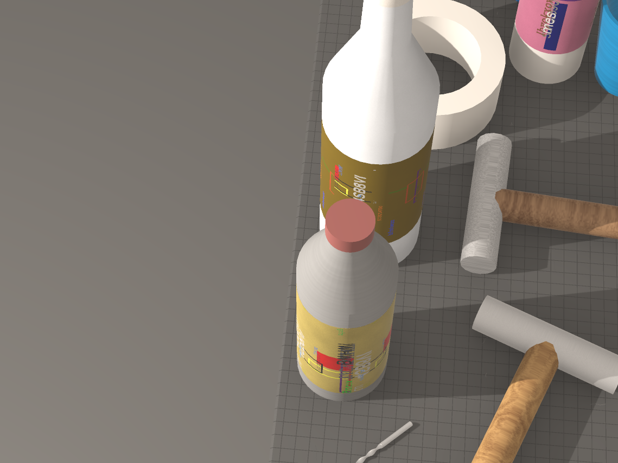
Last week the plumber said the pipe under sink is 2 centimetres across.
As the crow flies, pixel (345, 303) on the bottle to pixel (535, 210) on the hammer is 24 centimetres.
